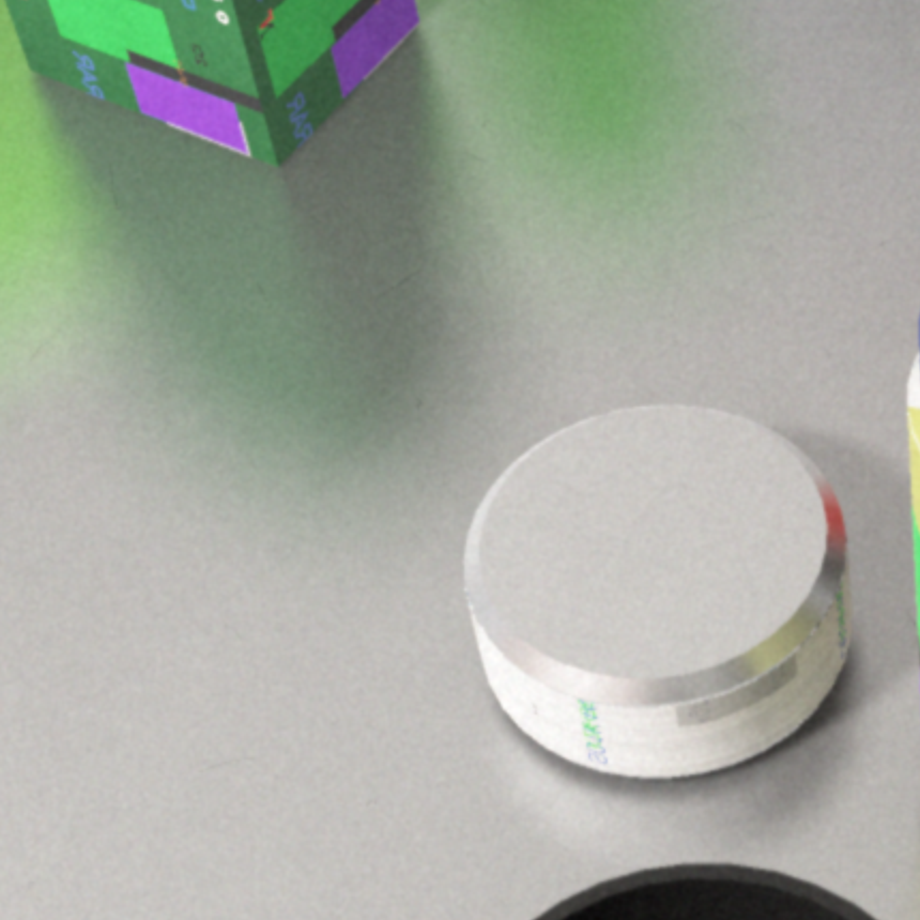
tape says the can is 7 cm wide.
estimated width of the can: 7 cm
